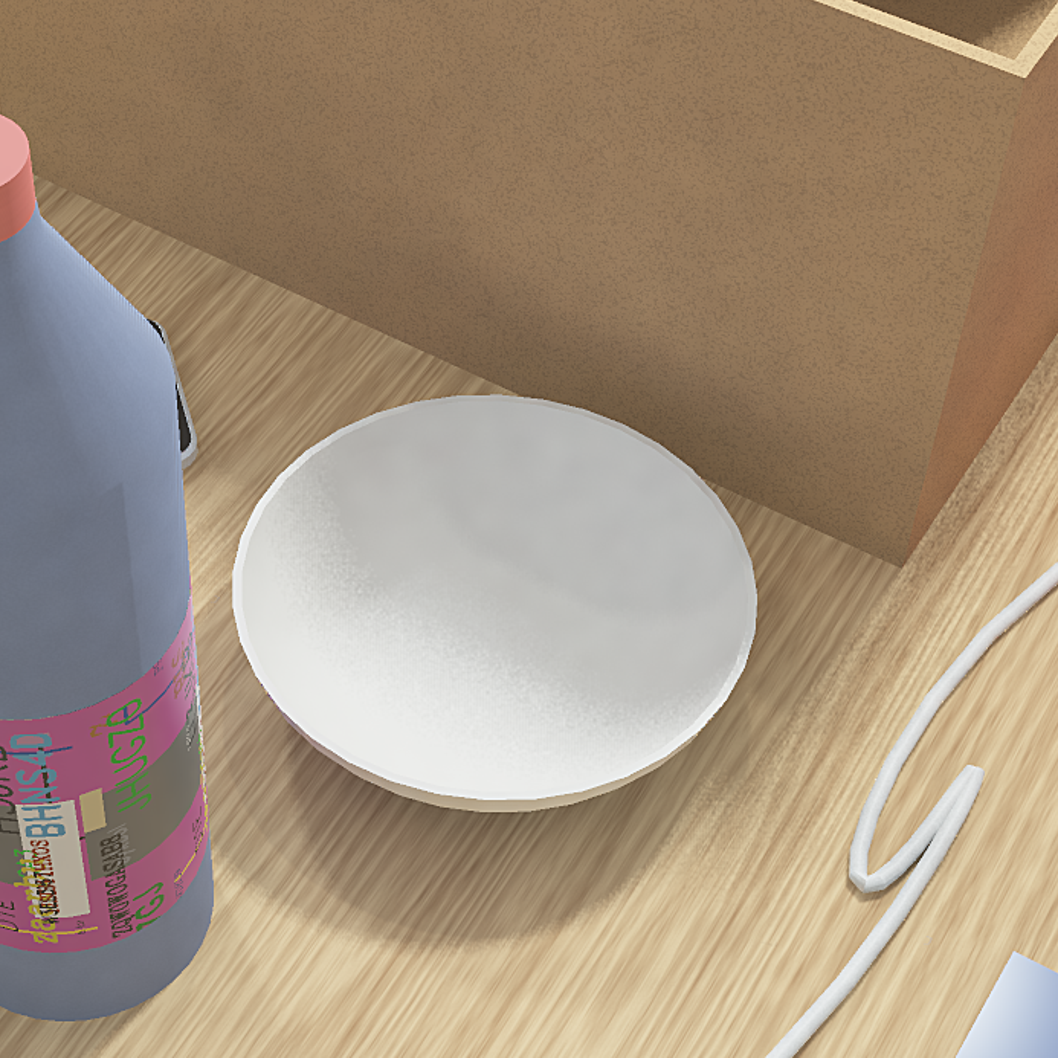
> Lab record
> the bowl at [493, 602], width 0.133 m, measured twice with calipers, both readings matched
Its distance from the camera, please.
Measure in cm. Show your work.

True size = 13.3 cm (your figure)
Endpoints: (232, 603), (756, 603)
Size in the image = 756 − 232 = 524 px
Focal length ≈ 2550 px
Distance = focal length × true size / size in the image = 2550 × 13.3 / 524 = 64.7 cm
